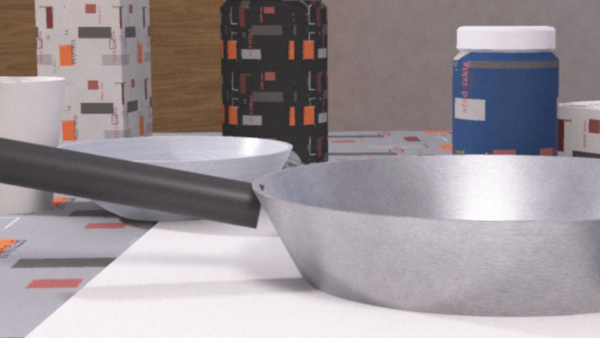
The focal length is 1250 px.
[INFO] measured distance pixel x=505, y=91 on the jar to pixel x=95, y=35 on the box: 34 cm
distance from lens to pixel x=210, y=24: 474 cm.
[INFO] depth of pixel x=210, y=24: 474 cm
